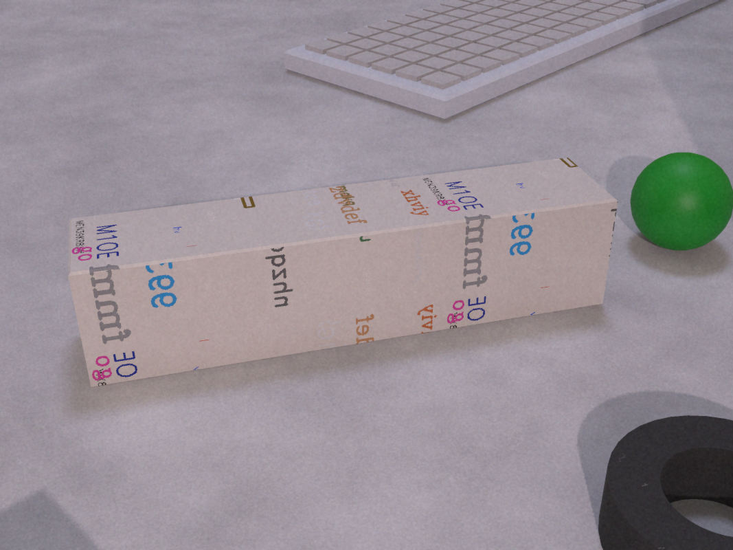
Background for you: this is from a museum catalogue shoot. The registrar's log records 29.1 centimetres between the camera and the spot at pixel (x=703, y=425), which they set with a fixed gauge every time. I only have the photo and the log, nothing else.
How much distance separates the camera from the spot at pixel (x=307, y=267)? 34.4 centimetres
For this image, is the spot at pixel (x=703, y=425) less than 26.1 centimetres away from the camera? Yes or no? no
